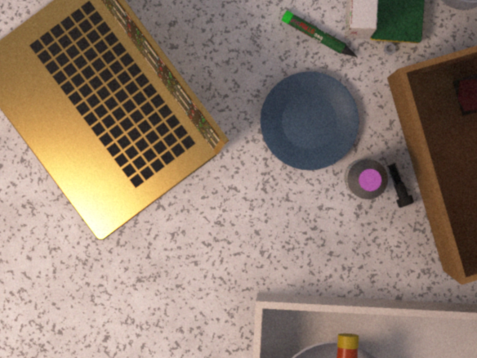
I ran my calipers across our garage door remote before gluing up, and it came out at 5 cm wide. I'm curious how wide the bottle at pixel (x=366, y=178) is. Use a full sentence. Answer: Edge to edge, the bottle at pixel (x=366, y=178) spans 6 cm.
